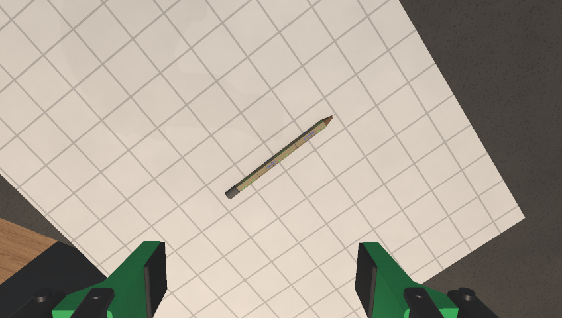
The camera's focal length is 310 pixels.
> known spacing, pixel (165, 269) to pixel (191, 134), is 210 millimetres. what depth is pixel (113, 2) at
288 millimetres.
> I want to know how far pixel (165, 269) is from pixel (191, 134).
210 millimetres.
